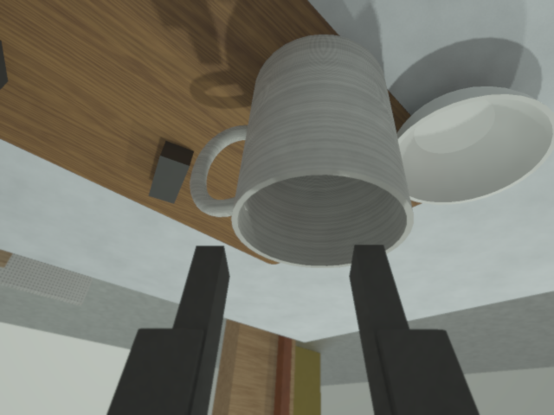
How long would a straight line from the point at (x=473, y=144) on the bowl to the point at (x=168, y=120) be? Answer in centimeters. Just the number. 23.3
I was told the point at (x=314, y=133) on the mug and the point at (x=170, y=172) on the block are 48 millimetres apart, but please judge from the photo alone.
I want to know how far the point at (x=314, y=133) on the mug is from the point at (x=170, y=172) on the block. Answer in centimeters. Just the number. 17
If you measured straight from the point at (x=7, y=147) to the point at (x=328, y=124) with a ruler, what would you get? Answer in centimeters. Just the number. 30.2
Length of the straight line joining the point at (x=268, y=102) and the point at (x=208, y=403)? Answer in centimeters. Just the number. 14
